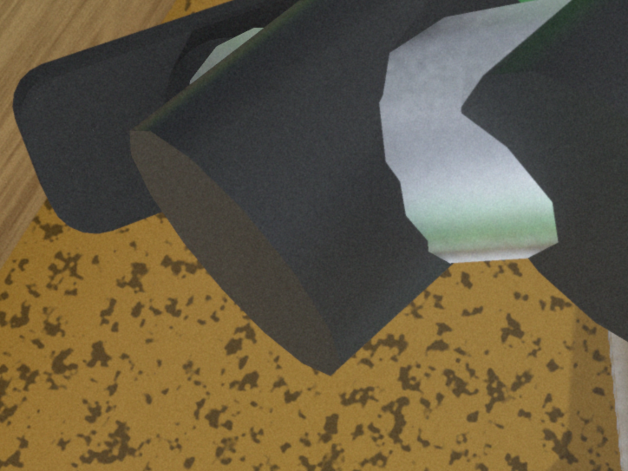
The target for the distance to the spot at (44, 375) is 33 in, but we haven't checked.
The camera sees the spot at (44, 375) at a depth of 27 in.
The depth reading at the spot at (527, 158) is 8 in.
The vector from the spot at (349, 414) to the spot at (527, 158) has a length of 18 in.
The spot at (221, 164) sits 9 in from the camera.
